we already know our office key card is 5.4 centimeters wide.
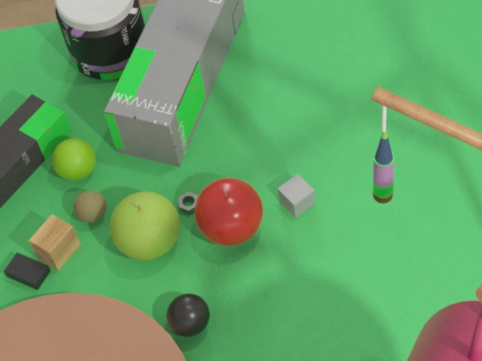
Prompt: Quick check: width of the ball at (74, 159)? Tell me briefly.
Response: The physical width of the ball at (74, 159) comes out to 4.1 centimeters.

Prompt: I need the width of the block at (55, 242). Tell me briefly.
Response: Width-wise, the block at (55, 242) comes in at 4.2 centimeters.

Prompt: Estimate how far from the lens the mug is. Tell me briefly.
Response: The distance from the camera to the mug is 70.5 centimeters.

